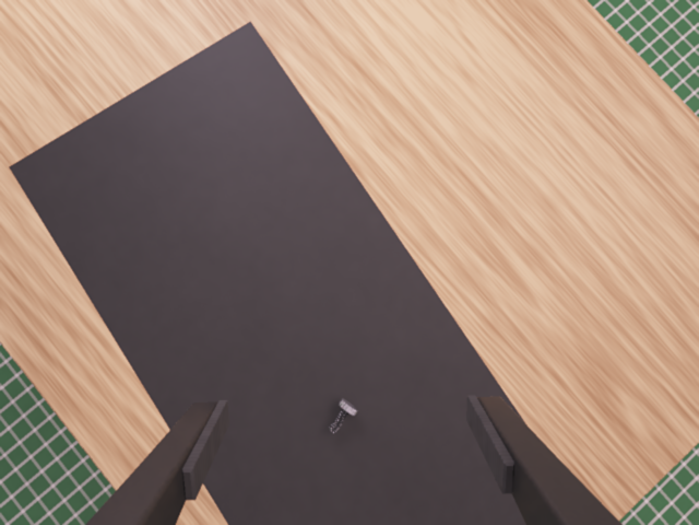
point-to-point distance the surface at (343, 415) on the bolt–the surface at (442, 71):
10.8in.
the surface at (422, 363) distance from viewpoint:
13.3in.
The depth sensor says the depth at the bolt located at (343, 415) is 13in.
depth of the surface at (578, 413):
13.5in.
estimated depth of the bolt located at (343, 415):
13in.
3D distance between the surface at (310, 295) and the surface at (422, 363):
3.9in.
